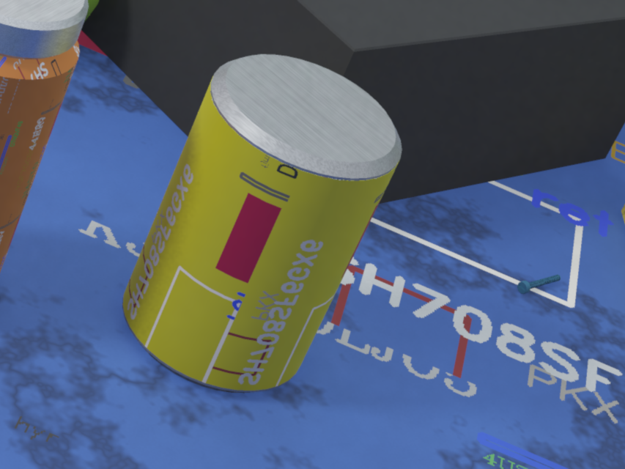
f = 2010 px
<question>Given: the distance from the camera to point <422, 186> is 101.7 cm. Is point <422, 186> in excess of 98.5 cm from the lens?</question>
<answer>yes</answer>
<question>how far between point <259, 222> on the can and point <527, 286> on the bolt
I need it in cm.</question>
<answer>23.8 cm</answer>
